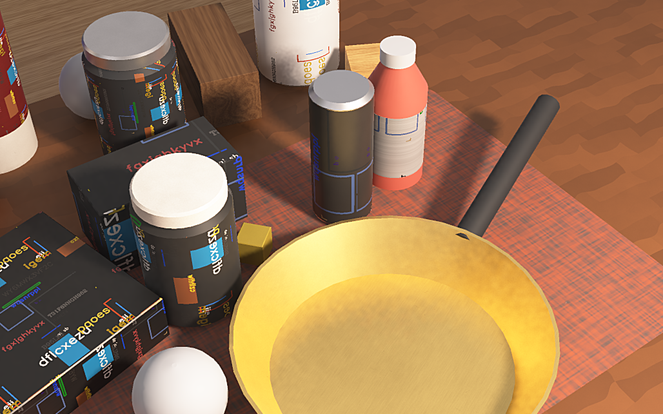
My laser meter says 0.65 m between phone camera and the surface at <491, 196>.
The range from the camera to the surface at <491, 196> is 0.65 m.
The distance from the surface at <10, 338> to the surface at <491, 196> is 0.32 m.
